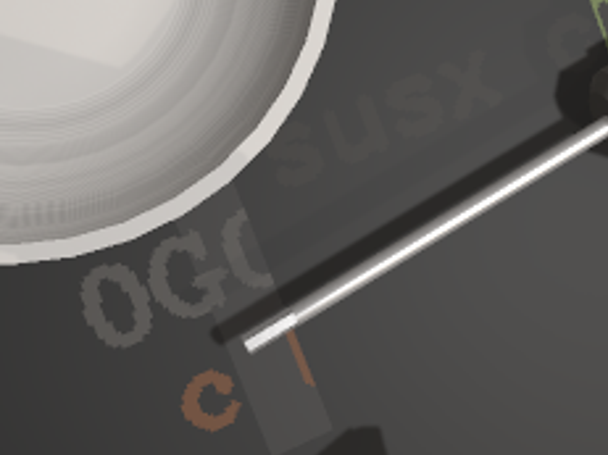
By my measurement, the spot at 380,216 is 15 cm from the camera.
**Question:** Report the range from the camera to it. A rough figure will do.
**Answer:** 15 cm

